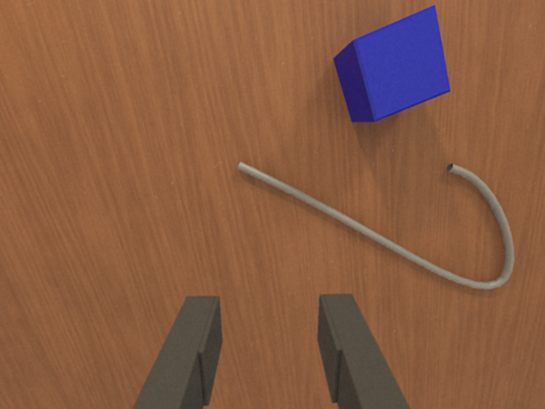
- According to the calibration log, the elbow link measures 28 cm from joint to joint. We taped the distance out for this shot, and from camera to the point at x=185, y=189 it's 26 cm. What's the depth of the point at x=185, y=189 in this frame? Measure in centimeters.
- Depth: 26 cm.
